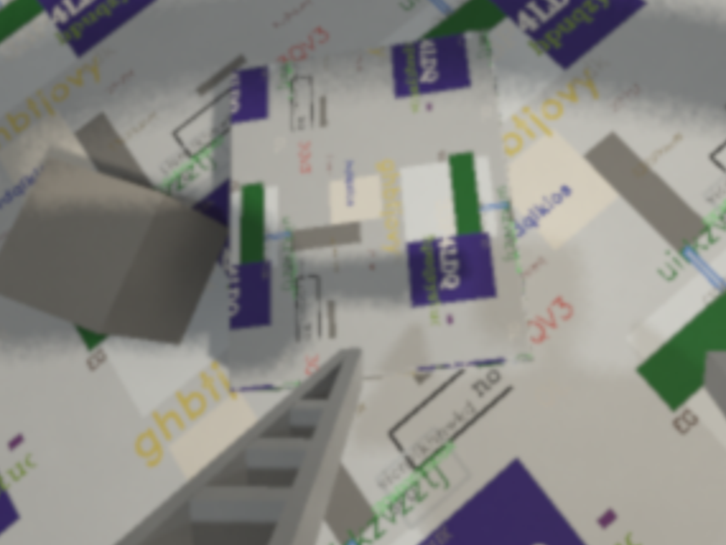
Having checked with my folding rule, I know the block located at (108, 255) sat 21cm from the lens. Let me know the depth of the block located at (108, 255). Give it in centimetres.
21cm

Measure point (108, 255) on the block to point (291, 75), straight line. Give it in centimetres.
About 8.3cm

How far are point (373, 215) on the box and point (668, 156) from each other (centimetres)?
About 10.5cm

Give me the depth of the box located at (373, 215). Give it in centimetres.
About 20.9cm

